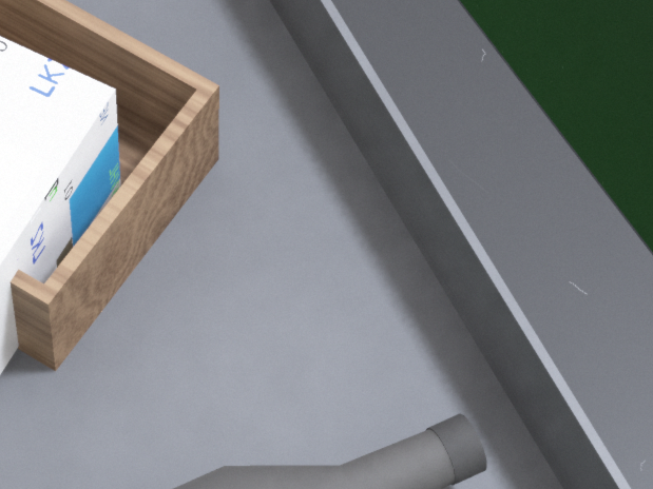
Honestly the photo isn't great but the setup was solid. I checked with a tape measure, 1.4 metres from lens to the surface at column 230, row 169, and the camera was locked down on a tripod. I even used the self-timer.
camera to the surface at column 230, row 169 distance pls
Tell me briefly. Depth: 1.4 metres.
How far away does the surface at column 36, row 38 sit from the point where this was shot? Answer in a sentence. The camera is 1.4 metres from the surface at column 36, row 38.
